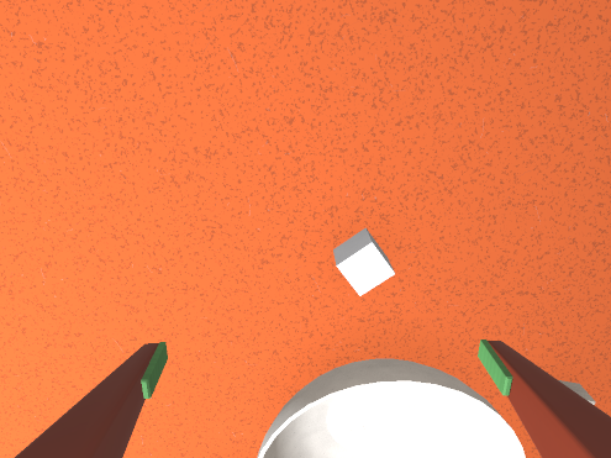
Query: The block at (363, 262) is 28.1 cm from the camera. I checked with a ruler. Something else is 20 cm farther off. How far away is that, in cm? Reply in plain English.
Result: It works out to 48.1 cm.
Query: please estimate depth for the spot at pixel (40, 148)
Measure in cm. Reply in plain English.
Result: The camera is separated from the spot at pixel (40, 148) by 28.1 cm.
